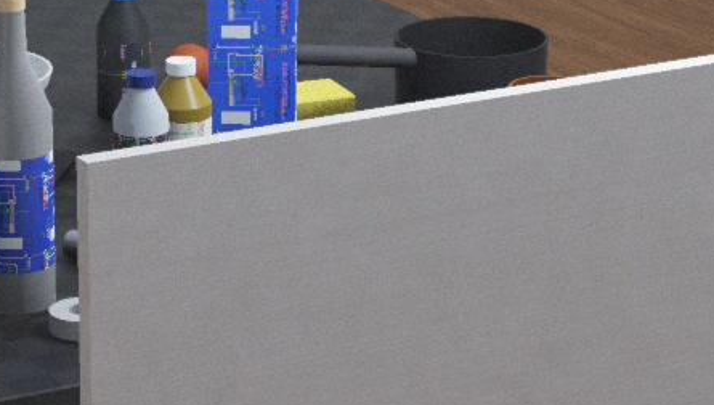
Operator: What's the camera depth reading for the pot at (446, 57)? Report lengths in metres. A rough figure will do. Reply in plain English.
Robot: Somewhere near 3.6 m.
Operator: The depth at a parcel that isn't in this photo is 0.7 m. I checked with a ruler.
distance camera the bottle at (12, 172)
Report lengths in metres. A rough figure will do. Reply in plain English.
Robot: Close to 3.1 m.
